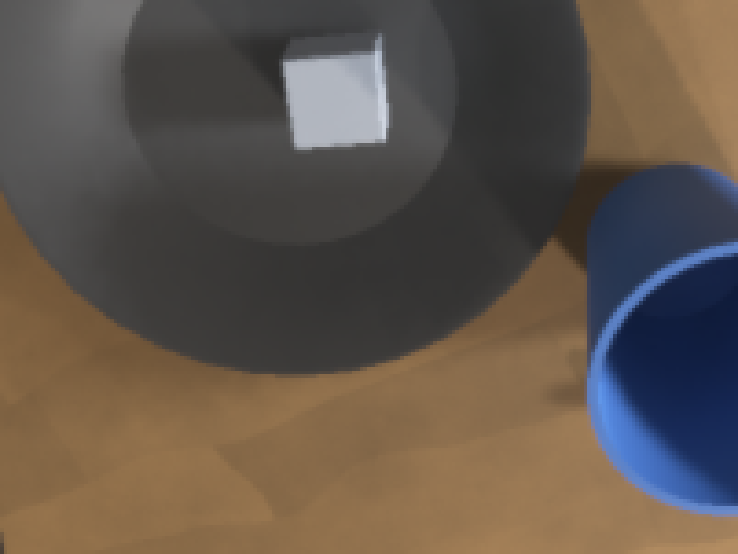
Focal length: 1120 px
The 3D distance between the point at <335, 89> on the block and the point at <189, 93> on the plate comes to 5.8 cm.
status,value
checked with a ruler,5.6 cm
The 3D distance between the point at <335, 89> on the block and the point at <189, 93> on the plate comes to 5.6 cm.
